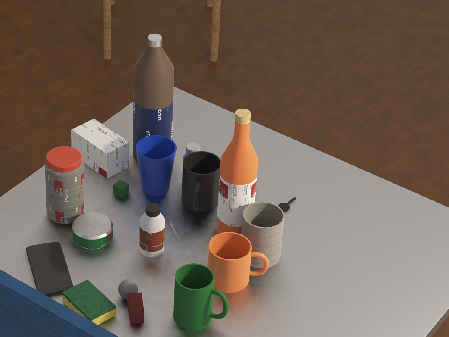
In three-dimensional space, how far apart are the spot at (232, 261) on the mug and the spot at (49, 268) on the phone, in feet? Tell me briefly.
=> Just about 1.2 ft.
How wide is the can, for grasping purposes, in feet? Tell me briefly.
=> Just about 0.3 ft.
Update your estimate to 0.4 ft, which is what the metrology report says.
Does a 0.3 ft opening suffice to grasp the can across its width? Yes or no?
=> no
